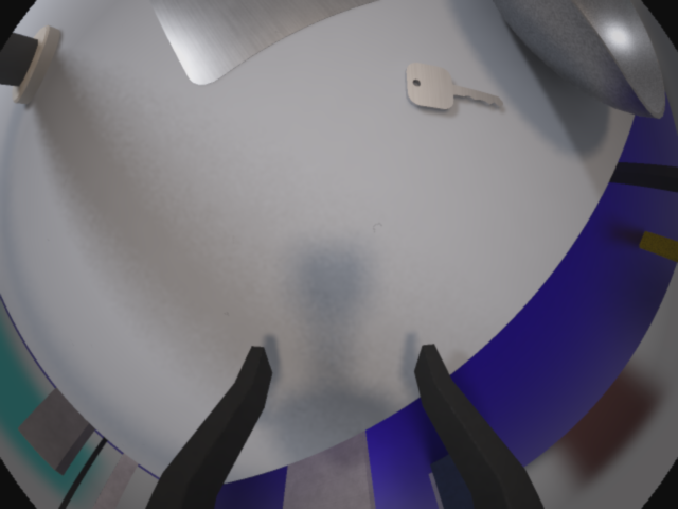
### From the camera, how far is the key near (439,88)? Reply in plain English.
0.091 metres, roughly.

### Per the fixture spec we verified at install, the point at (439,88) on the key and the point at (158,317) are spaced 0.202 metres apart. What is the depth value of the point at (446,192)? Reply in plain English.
Depth: 0.108 metres.

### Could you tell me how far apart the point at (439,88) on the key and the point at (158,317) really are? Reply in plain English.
It comes to 0.202 metres.

